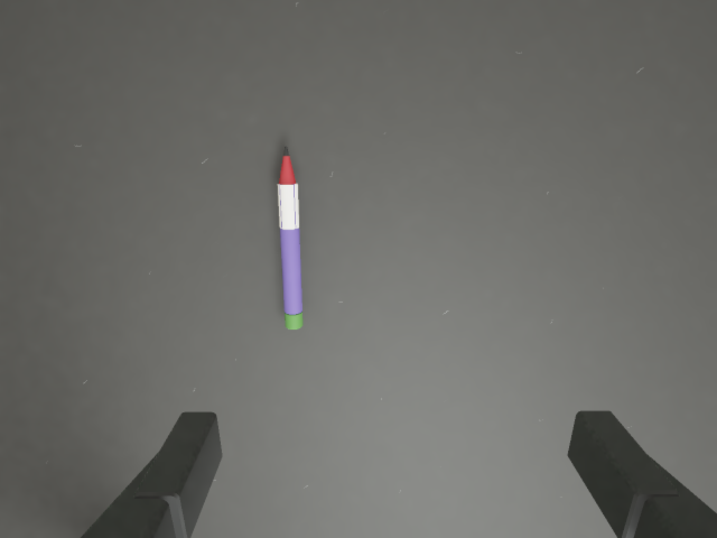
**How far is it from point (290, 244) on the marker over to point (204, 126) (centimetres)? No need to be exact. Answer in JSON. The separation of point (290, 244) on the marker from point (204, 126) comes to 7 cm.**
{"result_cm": 7}

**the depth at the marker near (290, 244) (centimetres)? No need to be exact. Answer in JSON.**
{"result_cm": 22}

